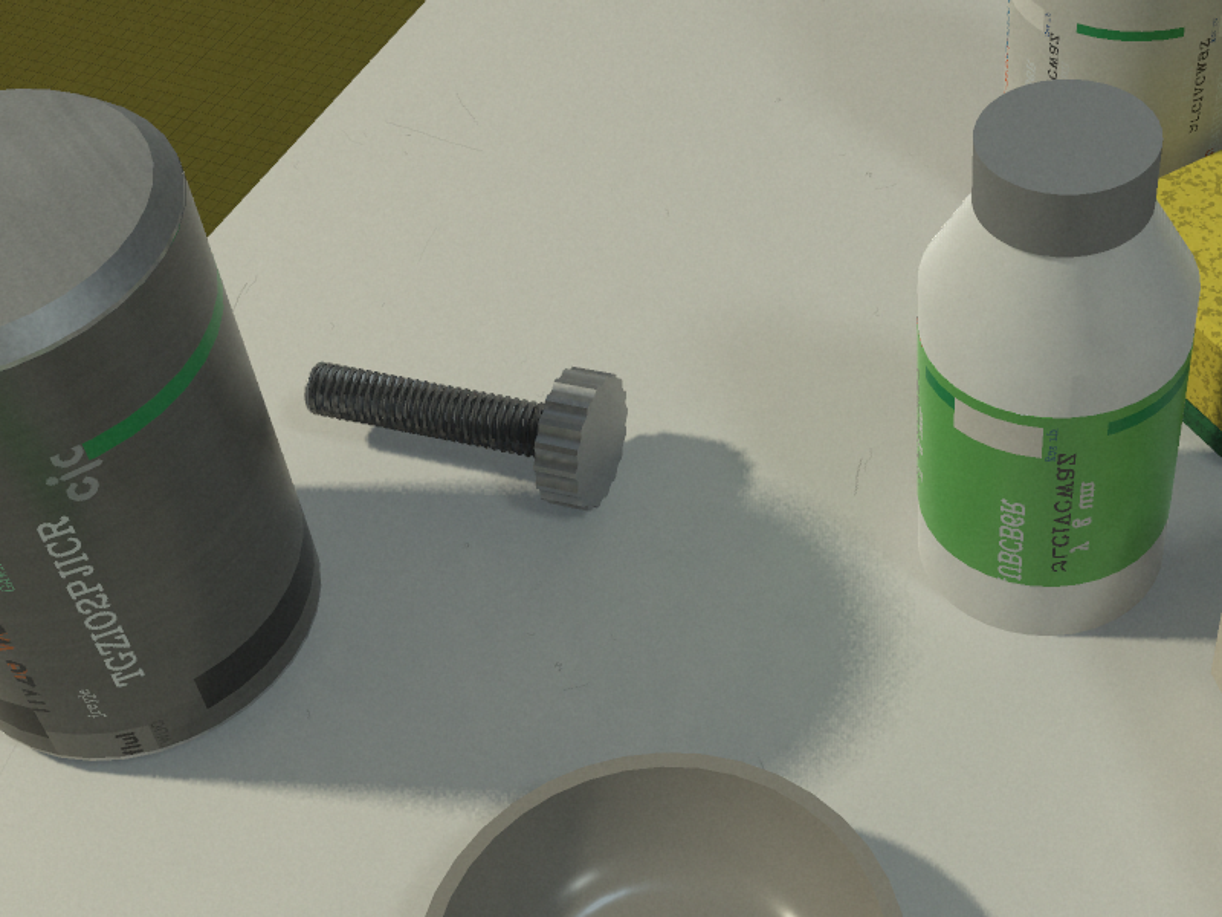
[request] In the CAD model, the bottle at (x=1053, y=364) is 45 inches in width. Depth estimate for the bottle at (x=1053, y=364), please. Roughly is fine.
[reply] 13 inches
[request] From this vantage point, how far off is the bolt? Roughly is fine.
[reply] 15 inches
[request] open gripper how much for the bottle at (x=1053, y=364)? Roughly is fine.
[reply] Roughly 2 inches. The 45 inches figure must have the wrong number or unit.
